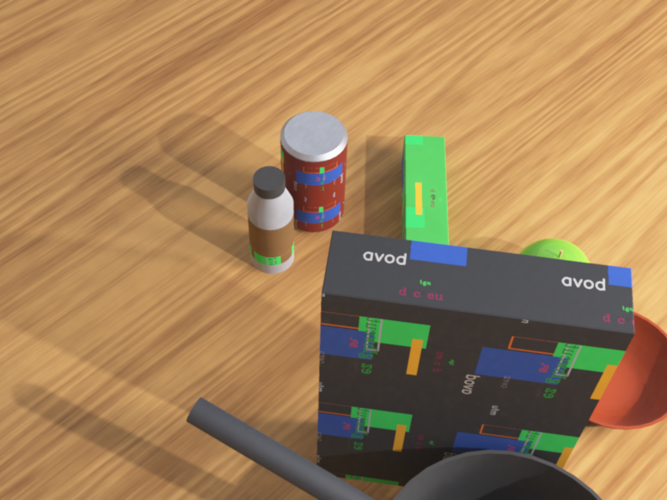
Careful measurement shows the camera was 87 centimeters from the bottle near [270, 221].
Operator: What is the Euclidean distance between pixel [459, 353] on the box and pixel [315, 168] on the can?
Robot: 30.7 centimeters
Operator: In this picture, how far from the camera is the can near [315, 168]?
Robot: 88.3 centimeters
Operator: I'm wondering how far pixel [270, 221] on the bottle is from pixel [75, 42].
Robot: 40.3 centimeters
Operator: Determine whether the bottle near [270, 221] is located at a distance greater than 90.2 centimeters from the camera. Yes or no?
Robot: no
